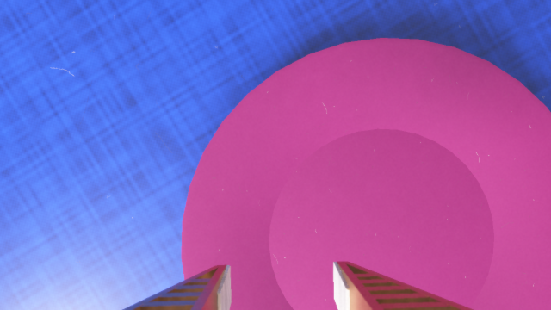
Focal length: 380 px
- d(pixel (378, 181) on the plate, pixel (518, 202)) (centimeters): 9
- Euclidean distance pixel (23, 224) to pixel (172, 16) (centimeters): 17
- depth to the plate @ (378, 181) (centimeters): 24
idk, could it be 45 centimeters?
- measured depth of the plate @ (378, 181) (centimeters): 24
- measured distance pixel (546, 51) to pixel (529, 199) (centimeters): 10
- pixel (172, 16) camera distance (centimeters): 24
